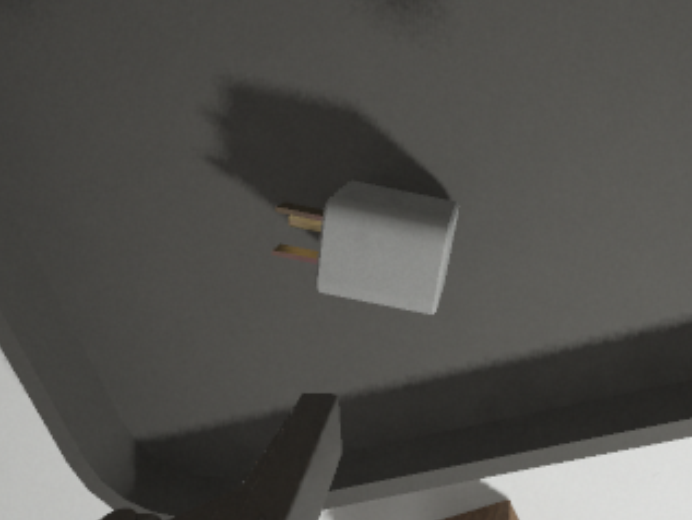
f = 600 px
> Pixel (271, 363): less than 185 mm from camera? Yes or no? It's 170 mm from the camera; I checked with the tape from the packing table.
yes
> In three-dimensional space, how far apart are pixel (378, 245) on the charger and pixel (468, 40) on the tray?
I get 50 mm.
